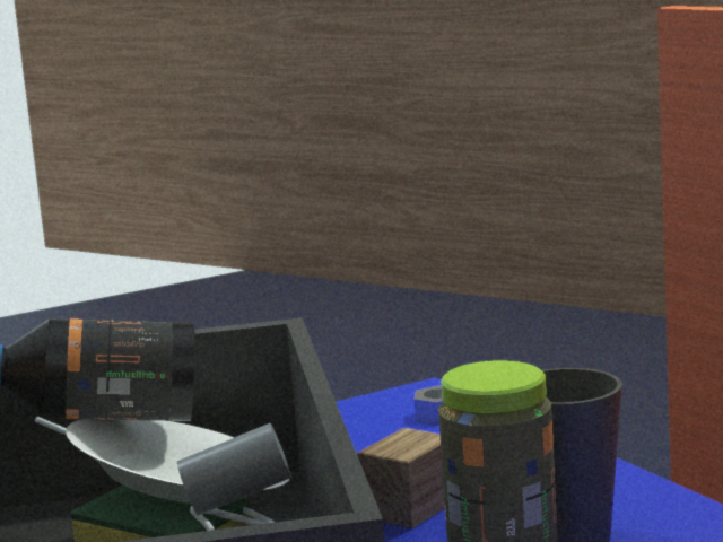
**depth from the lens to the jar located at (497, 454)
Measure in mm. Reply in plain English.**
The depth is 902 mm.

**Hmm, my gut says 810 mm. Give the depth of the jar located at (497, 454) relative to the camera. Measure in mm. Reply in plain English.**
It's 902 mm away.

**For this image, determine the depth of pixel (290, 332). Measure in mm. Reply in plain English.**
I'd say 1112 mm.

